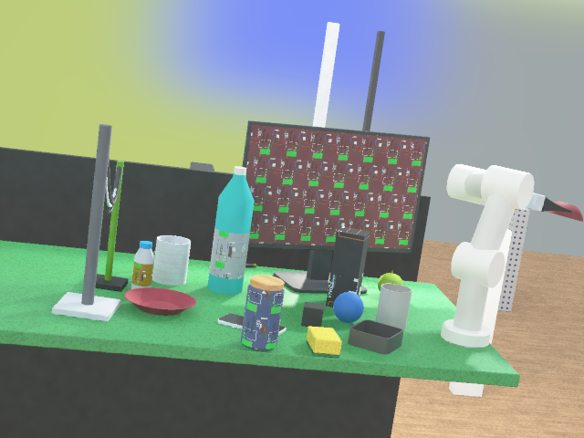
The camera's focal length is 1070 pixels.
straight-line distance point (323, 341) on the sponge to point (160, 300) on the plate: 1.5 ft.
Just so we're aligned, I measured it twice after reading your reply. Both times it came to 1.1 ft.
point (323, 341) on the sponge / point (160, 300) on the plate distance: 1.1 ft.
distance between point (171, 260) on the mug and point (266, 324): 1.2 ft.
